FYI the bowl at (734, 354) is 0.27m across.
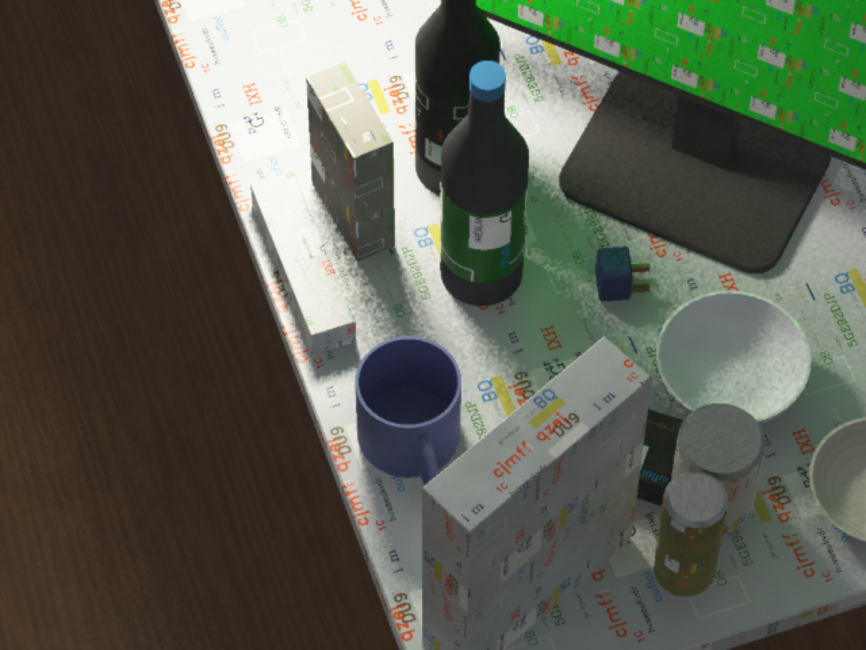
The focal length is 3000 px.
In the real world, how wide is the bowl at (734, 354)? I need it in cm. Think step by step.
Actual size = 27.0 cm, as given
There's nothing to calculate: the width is 27.0 cm.
